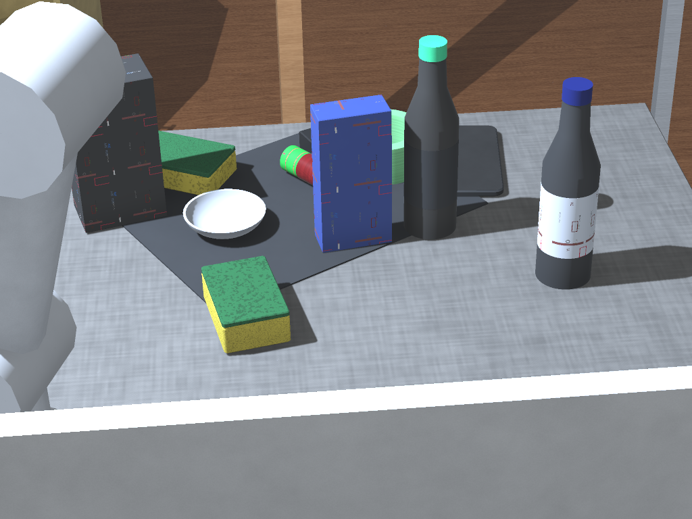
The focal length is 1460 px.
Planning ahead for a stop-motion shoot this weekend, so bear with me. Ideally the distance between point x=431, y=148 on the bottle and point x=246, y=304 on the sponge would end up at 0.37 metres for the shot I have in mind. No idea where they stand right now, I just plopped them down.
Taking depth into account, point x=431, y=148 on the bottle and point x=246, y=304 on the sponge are 0.27 metres apart.
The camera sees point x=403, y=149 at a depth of 1.73 metres.
